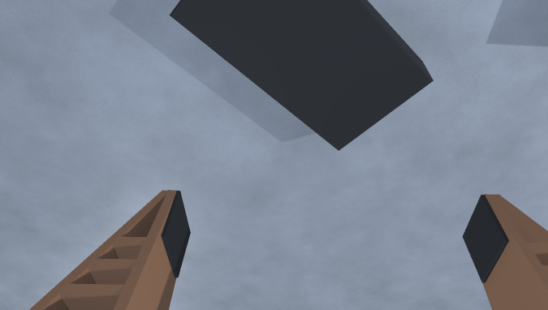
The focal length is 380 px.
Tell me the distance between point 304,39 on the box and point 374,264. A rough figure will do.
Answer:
25 centimetres
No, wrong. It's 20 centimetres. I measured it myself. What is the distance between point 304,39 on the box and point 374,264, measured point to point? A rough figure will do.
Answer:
20 centimetres
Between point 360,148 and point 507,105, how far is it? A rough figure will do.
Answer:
8 centimetres
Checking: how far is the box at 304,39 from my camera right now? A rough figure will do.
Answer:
16 centimetres
